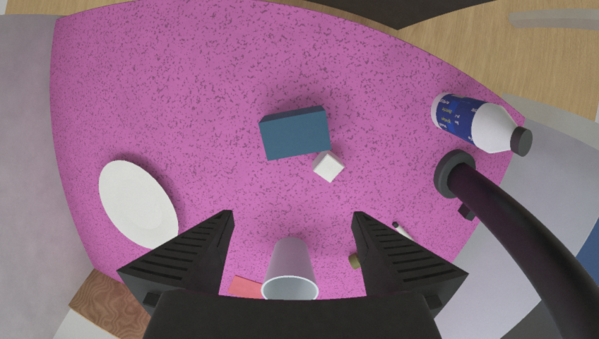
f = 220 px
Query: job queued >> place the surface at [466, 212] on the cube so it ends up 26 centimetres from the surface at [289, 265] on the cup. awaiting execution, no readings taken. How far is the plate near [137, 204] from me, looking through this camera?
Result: 35.2 centimetres
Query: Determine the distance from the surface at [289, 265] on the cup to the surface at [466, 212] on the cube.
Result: 34.9 centimetres
